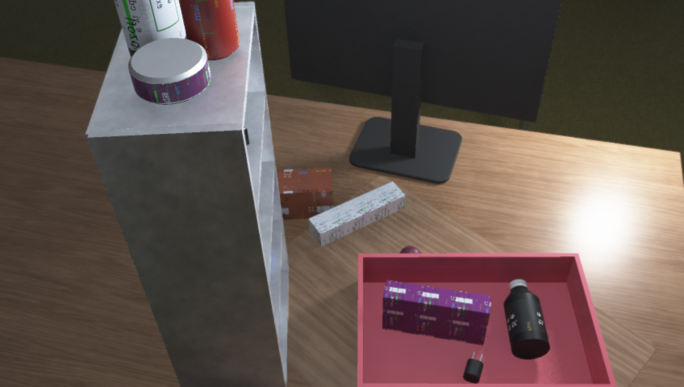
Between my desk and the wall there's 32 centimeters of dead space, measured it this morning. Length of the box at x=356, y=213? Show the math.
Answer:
Depth: about 134.0 cm
Endpoints: (312, 233), (403, 192)
Apparent size = sqrt((403 - 312)^2 + (233 - 192)^2) = 100 px
Focal length: about 690 px
True size = depth * apparent size / focal length = 134.0 * 100 / 690 = 19.4 cm
